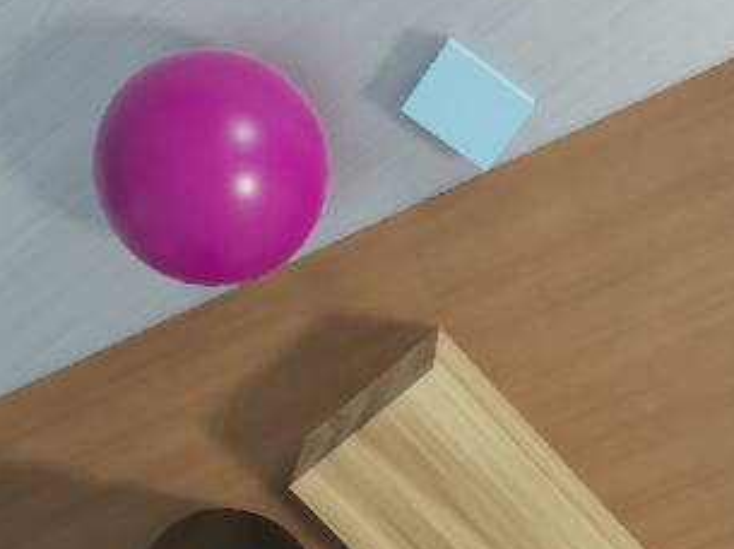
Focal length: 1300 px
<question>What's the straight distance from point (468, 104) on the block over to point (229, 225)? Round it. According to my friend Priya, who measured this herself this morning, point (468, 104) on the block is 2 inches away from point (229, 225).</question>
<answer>2 inches</answer>
